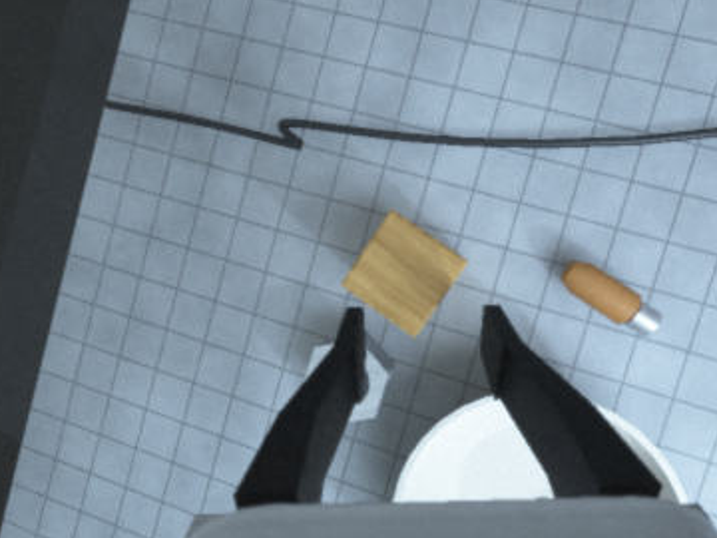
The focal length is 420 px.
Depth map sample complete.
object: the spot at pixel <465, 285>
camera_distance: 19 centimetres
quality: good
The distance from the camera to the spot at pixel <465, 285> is 19 centimetres.
